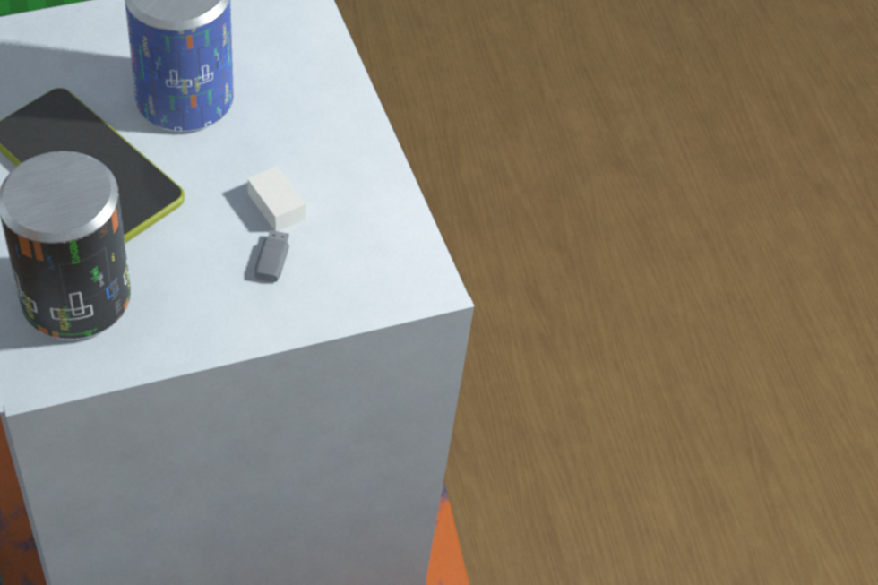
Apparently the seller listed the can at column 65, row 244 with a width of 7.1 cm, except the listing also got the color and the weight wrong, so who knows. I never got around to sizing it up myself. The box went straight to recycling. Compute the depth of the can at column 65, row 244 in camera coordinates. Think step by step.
Actual size ≈ 7.1 cm
Opposite edges: (10, 258), (123, 232)
Apparent size = sqrt((123 - 10)^2 + (258 - 232)^2) = 116 px
Focal length ≈ 1450 px
Depth = focal length * actual size / apparent size = 1450 * 7.1 / 116 = 88.8 cm
